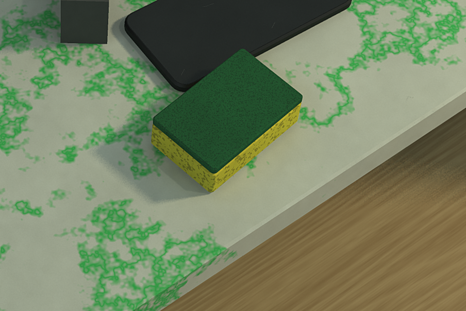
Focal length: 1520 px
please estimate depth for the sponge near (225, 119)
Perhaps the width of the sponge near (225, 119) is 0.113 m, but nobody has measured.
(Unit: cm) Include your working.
True size ≈ 6.3 cm
Edge pixels: (196, 83), (256, 154)
Apparent size = sqrt((256 - 196)^2 + (154 - 83)^2) = 93 px
Distance = focal length * true size / apparent size = 1520 * 6.3 / 93 = 103.0 cm
